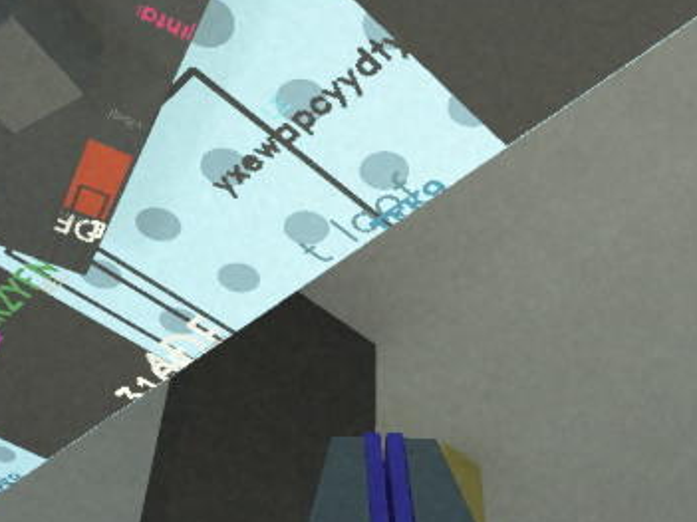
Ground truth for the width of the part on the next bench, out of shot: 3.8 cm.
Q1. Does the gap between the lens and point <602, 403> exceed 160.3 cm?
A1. yep

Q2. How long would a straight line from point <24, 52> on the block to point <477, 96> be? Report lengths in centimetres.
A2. approximately 17.1 cm

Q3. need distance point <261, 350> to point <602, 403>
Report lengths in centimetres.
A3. approximately 86.3 cm

